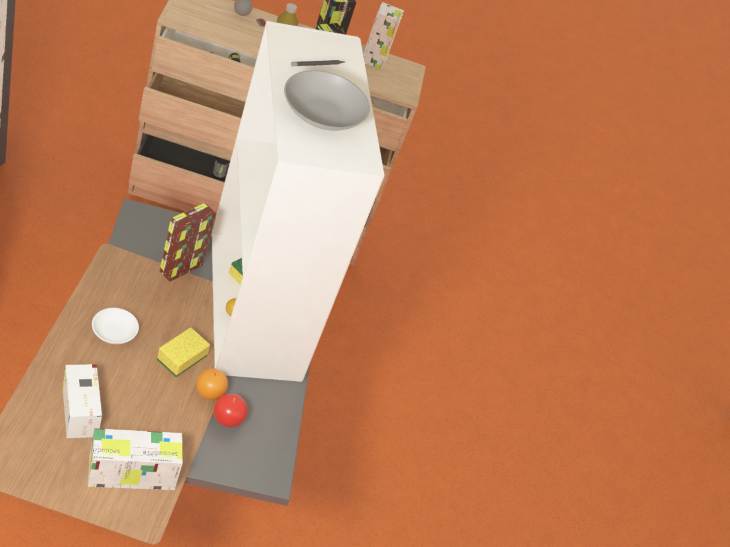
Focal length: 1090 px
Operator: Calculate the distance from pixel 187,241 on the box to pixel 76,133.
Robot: Roughly 5.5 feet.
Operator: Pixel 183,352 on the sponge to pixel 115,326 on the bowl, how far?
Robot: Roughly 0.5 feet.
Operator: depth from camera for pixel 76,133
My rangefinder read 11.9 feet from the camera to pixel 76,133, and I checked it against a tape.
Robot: 11.9 feet.
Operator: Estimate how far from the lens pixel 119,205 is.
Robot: Roughly 11.4 feet.
